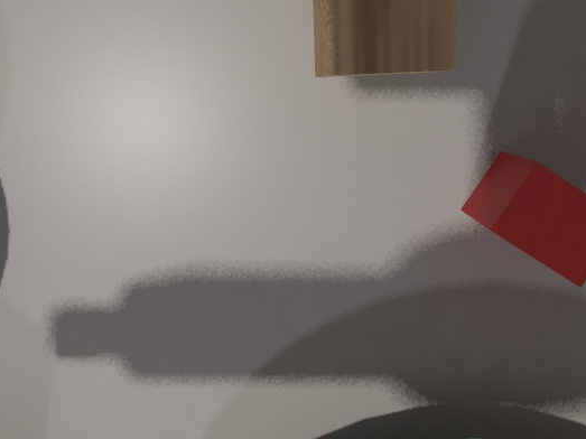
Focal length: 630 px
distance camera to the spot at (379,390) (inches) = 7.1
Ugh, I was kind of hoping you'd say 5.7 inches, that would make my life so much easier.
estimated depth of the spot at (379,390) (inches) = 7.1
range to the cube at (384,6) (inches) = 5.2
